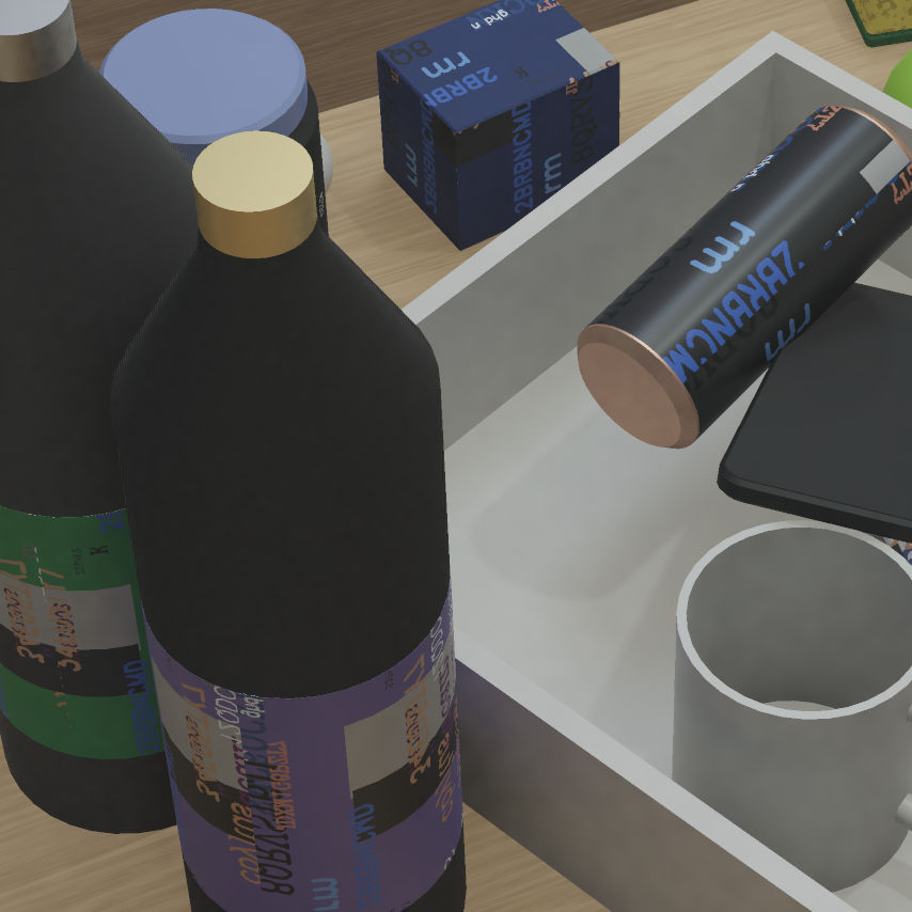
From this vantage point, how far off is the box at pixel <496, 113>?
1.193m

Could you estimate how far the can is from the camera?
1.075m

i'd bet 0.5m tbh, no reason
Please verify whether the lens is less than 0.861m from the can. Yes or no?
no

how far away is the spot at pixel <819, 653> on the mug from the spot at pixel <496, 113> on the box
0.262m

